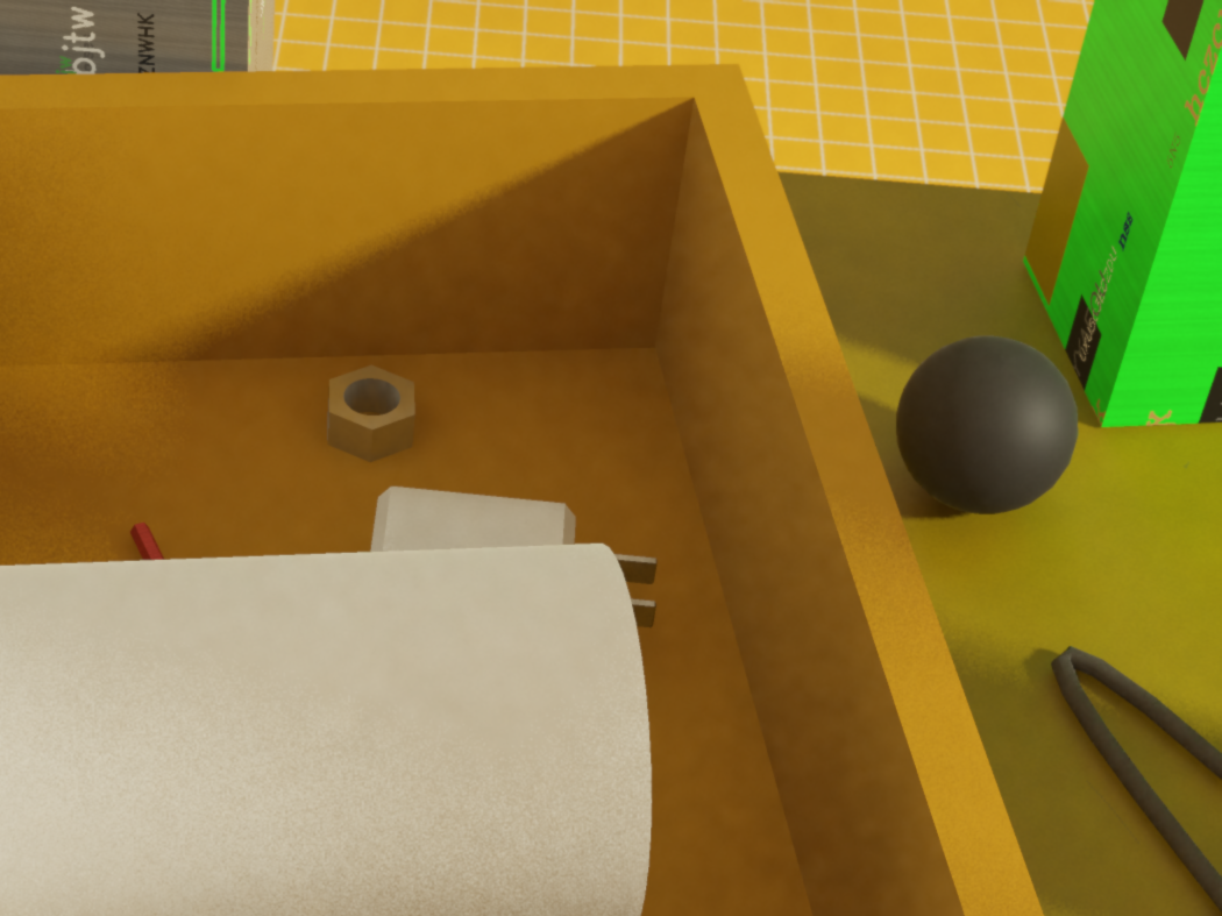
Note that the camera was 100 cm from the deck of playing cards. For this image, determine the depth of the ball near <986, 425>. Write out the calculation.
Physical span ≈ 3.9 cm
Endpoints: (896, 424), (1077, 424)
Apparent span = 1077 - 896 = 181 px
Focal length ≈ 2600 px
Distance = focal length × physical span / apparent span = 2600 × 3.9 / 181 = 56.0 cm
